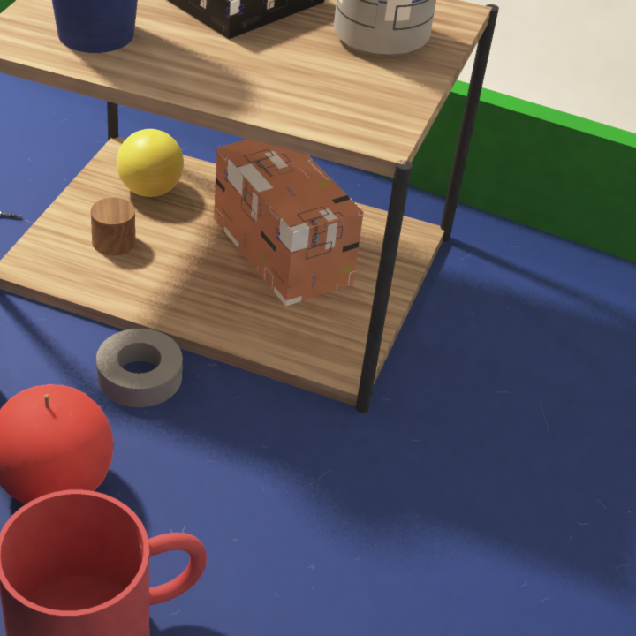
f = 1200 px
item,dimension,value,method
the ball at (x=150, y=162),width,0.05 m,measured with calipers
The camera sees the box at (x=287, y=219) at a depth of 0.8 m.
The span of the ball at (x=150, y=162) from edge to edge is 0.05 m.
